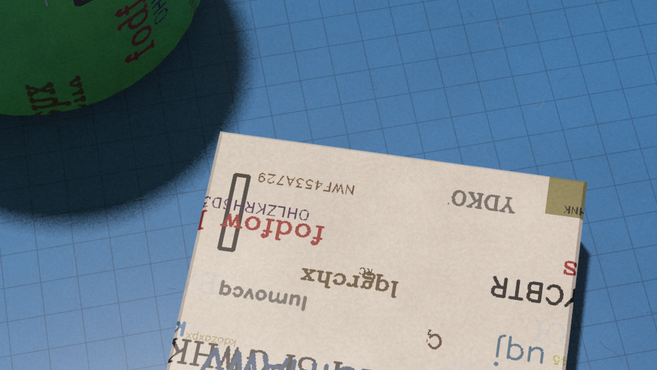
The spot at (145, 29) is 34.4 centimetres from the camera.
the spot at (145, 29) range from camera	34.4 centimetres.
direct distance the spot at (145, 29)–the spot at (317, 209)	5.1 centimetres.
